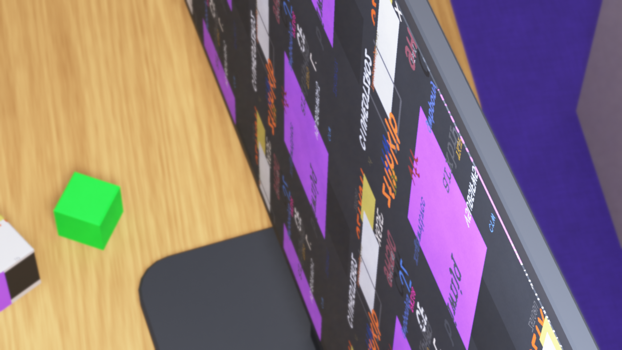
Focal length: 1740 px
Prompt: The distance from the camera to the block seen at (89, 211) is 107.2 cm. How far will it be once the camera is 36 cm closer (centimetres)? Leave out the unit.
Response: 71.2

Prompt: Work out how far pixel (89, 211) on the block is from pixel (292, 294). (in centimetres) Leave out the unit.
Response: 13.5

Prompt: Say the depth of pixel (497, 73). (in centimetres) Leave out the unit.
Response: 194.7

